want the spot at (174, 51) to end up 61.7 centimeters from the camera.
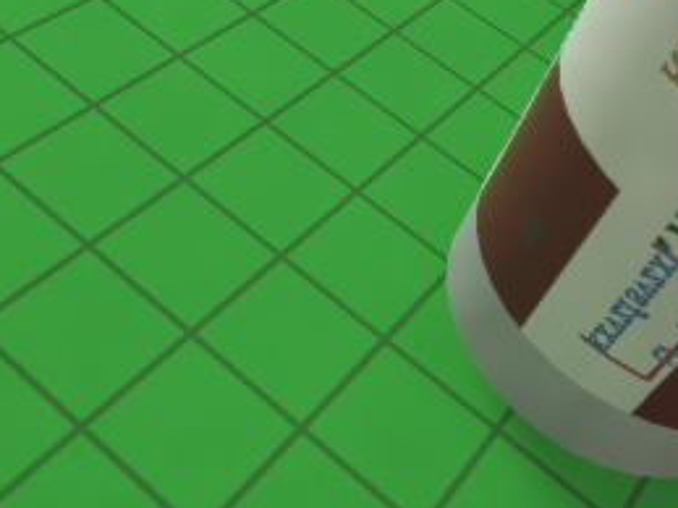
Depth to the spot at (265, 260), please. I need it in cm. 17
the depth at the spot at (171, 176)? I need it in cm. 17.5
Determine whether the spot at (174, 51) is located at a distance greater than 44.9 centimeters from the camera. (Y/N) N
